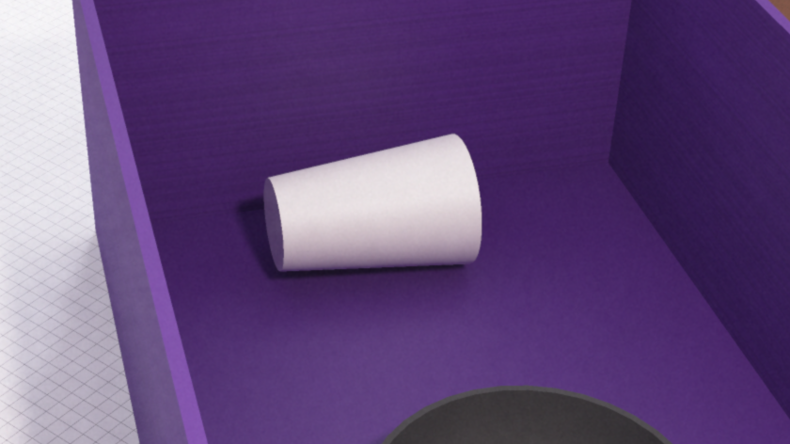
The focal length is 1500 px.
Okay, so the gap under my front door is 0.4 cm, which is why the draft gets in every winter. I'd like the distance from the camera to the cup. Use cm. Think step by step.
Real size ≈ 5.7 cm
Endpoints: (370, 153), (375, 267)
Size in the image = √((375 - 370)² + (267 - 153)²) = 114 px
Distance from the camera = focal length · real size / size in the image = 1500 · 5.7 / 114 = 75.0 cm
